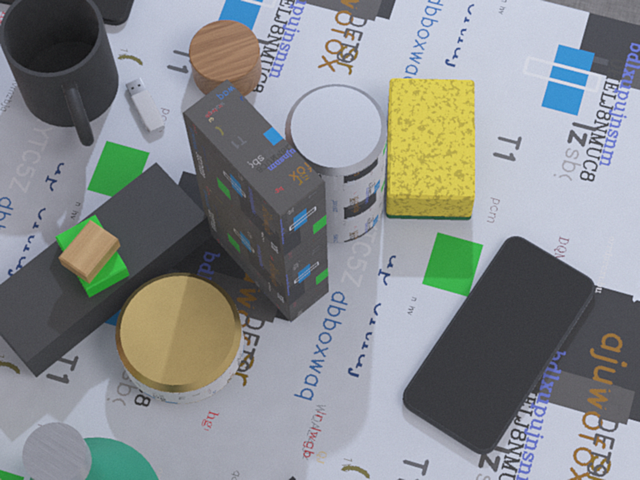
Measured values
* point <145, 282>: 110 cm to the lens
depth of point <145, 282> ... 110 cm
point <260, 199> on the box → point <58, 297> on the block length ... 21.5 cm
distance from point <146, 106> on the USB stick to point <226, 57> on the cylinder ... 7.3 cm
